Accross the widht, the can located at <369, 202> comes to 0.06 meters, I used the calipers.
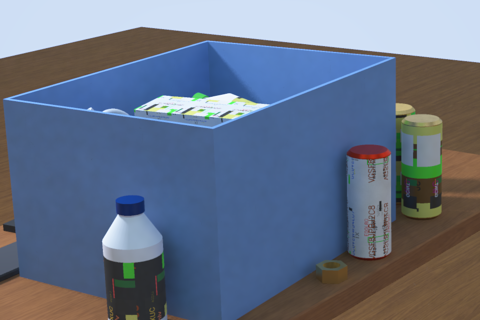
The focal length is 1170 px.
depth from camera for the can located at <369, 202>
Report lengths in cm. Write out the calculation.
Real size ≈ 6.0 cm (as stated)
Edges: (347, 202), (390, 202)
Apparent size = 390 - 347 = 43 px
Depth = focal length · real size / apparent size = 1170 · 6.0 / 43 = 163.3 cm
